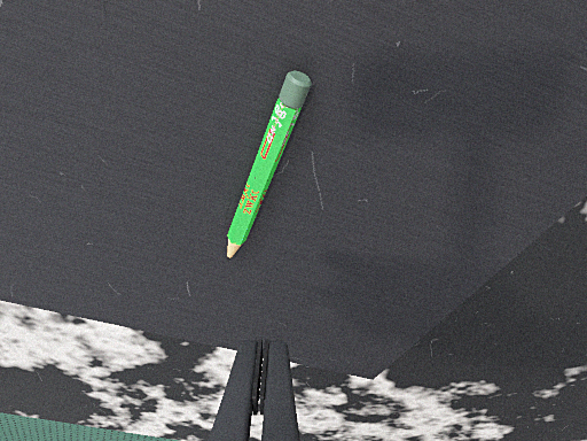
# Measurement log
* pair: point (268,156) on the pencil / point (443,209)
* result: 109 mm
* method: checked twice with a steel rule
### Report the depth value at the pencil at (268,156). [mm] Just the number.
214

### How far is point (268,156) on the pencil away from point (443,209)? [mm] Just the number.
109

